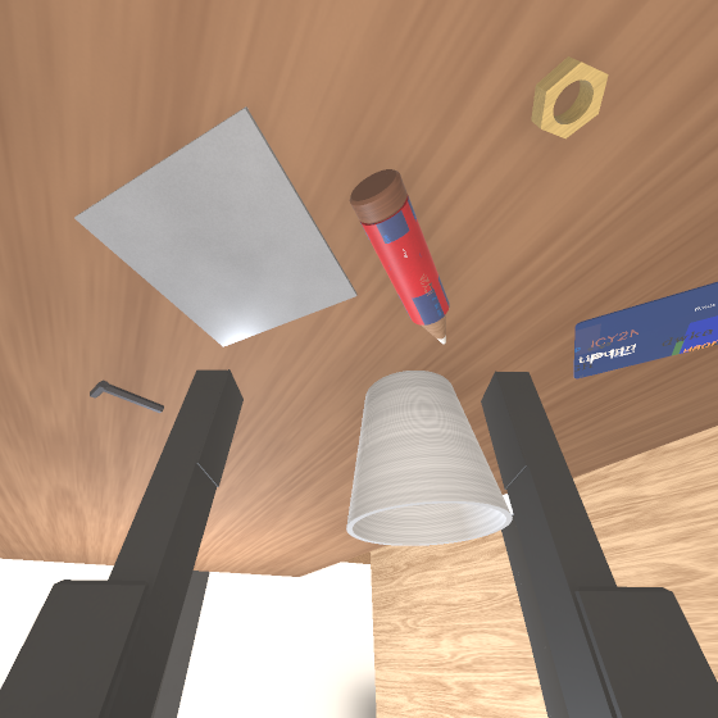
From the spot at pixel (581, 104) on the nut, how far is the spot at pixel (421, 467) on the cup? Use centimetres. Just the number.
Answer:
14.2
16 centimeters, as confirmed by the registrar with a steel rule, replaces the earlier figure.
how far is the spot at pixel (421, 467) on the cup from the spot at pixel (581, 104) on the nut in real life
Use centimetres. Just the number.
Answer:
16
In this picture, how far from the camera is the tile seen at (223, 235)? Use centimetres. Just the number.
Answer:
14.9
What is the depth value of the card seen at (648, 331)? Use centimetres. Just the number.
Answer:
20.4
